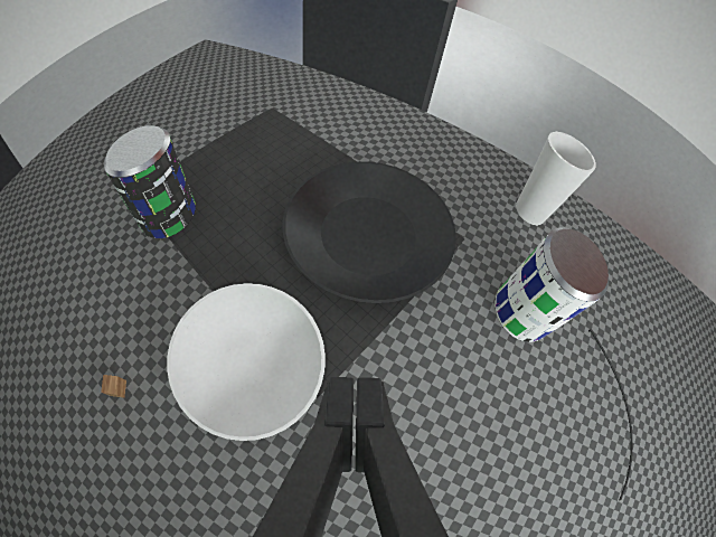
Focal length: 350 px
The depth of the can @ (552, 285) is 256 millimeters.
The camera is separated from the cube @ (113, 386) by 255 millimeters.
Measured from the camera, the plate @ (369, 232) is 380 millimeters away.
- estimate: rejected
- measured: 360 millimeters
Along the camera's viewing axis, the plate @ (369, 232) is 360 millimeters out.
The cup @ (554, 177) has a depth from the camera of 324 millimeters.
